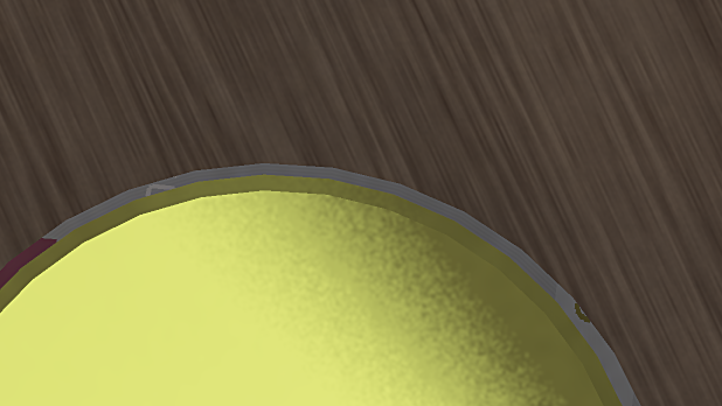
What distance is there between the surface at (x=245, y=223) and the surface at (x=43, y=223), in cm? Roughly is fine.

12

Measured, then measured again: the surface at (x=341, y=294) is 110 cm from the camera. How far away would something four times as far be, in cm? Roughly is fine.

440

